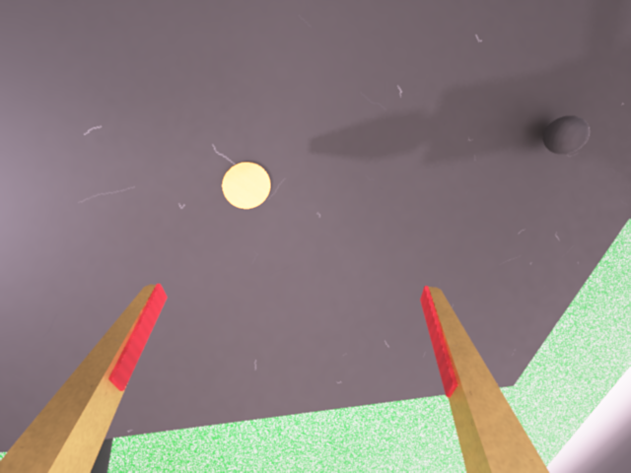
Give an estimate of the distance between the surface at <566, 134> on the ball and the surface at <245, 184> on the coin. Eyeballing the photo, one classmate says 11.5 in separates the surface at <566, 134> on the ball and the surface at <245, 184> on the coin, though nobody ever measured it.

approximately 8.2 in

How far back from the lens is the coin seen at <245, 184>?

approximately 6.5 in

